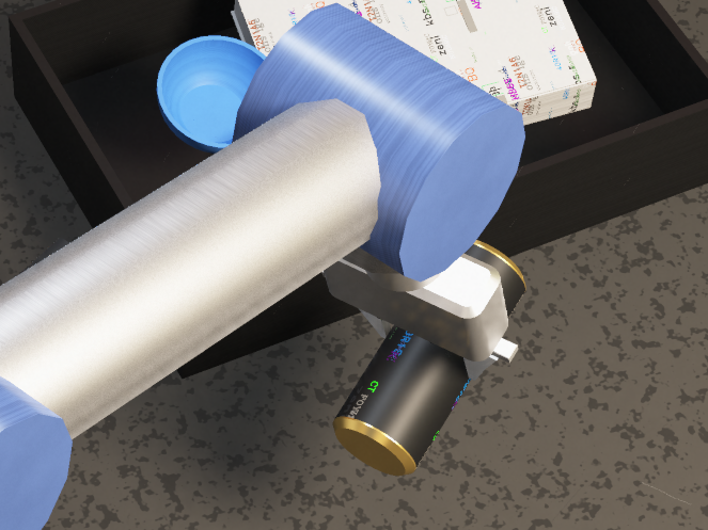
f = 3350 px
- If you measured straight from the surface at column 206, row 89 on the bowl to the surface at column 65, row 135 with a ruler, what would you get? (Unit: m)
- 0.09 m
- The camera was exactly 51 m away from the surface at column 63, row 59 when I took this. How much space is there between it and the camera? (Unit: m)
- That 51 m doesn't fit this picture. I'd estimate 2.17 m.
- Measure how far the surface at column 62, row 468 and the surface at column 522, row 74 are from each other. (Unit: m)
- 0.73 m
